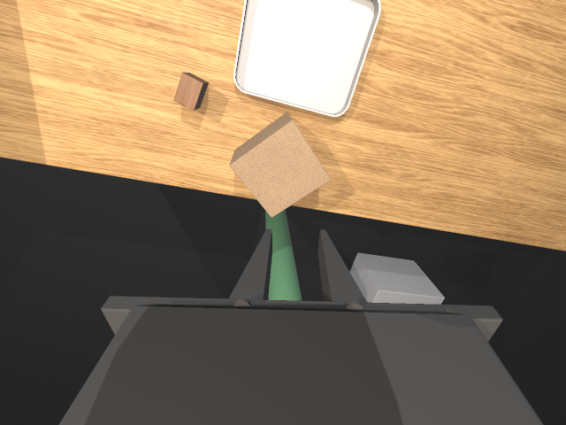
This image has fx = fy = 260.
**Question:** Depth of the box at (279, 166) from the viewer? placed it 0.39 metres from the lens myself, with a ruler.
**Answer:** 0.39 metres.

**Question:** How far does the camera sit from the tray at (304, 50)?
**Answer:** 0.406 metres.

